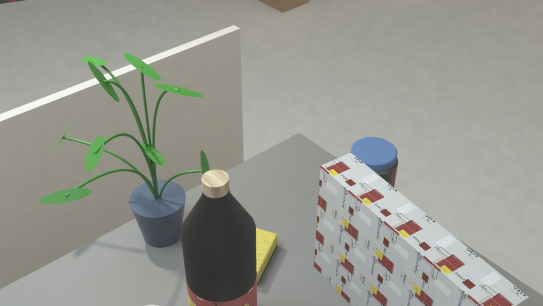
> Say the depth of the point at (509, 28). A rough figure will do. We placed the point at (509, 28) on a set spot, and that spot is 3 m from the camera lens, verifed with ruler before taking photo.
3 m
